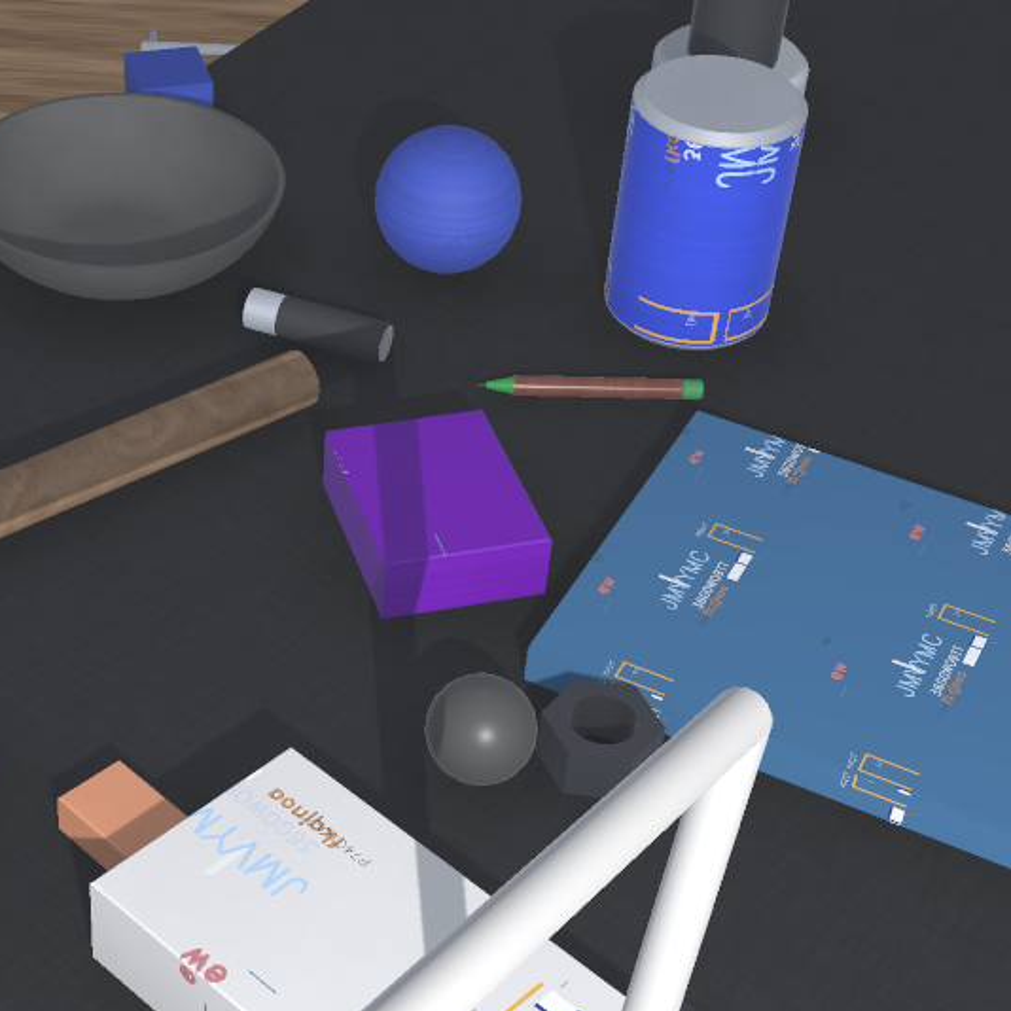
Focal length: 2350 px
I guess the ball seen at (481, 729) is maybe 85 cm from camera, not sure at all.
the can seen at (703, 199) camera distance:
99 cm
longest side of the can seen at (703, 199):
13 cm
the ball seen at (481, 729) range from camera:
82 cm
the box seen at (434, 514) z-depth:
91 cm
